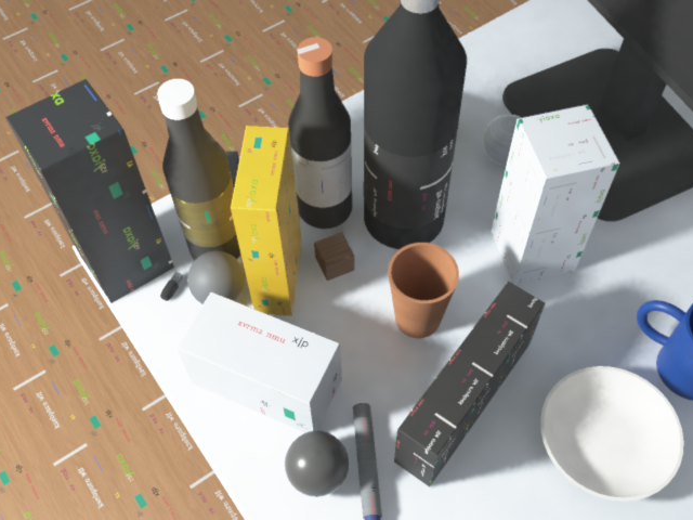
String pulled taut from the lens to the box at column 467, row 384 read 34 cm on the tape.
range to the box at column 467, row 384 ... 34 cm.
